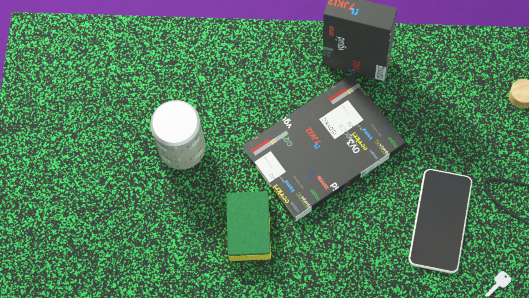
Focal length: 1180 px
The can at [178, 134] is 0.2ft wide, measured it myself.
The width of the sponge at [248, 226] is 0.2ft.
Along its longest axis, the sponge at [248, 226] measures 0.3ft.
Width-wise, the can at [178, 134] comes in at 0.2ft.
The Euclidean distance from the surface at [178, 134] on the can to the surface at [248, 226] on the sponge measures 0.5ft.
